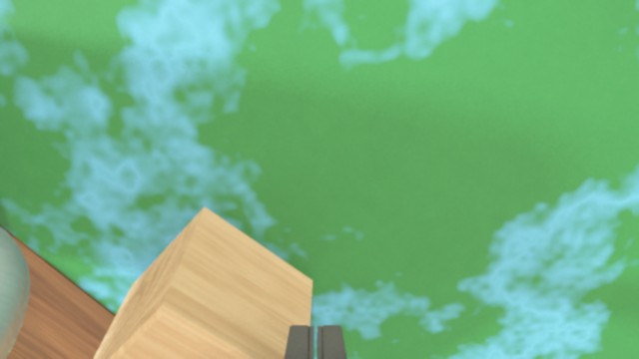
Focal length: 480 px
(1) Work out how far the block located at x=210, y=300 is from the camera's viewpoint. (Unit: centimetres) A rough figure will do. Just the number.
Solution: 12
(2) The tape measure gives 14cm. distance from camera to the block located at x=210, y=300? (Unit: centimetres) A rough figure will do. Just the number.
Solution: 14
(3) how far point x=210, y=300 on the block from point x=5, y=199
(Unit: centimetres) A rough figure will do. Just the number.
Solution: 9
